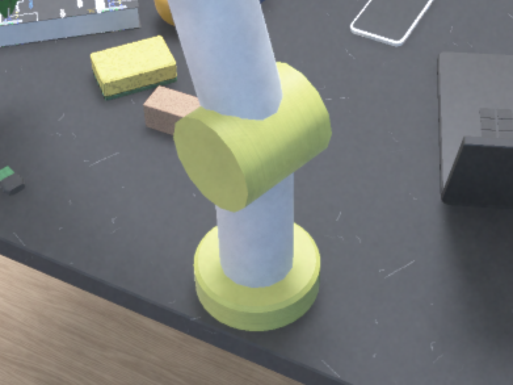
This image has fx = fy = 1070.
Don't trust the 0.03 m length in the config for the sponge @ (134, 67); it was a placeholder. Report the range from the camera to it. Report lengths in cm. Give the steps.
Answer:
True size: about 9.1 cm
Edge pixels: (96, 78), (172, 57)
Apparent size = sqrt((172 - 96)^2 + (78 - 57)^2) = 79 px
Distance = focal length * true size / apparent size = 1070 * 9.1 / 79 = 123.3 cm
